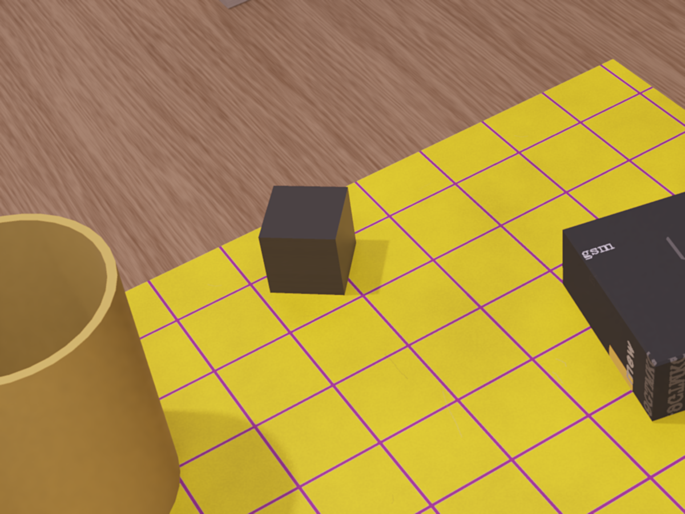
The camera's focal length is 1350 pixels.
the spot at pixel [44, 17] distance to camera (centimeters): 201
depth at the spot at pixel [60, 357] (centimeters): 39
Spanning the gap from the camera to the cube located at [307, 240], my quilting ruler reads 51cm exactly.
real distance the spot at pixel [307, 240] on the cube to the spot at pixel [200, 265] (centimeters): 6
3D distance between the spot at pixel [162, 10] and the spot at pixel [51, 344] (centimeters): 158
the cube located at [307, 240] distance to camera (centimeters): 51
